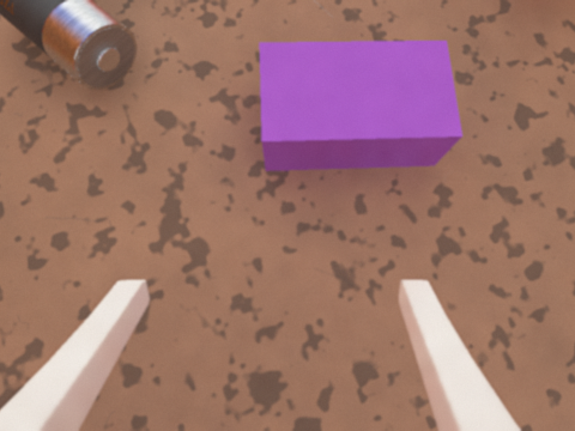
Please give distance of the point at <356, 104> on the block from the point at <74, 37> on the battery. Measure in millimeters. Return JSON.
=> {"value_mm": 120}
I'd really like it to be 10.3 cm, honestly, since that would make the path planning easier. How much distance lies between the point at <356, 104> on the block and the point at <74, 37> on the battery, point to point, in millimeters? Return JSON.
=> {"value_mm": 120}
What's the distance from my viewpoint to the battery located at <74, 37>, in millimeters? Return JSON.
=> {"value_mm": 171}
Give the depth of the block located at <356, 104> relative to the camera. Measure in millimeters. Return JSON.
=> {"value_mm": 164}
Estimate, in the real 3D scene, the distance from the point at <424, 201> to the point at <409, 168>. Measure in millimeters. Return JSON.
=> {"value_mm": 18}
